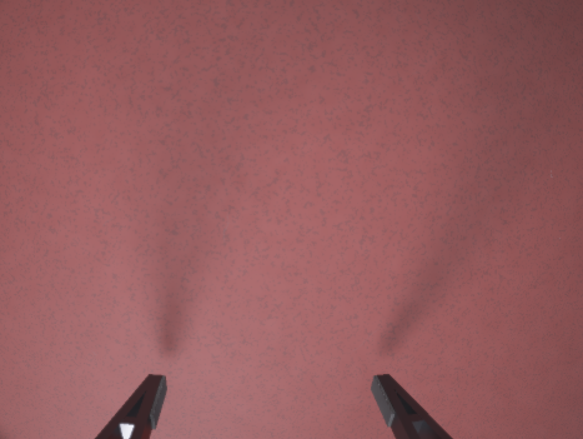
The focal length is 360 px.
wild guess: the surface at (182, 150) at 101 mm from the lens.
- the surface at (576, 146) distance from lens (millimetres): 115
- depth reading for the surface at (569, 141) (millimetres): 114
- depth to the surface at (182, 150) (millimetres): 98
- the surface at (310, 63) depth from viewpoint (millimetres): 97
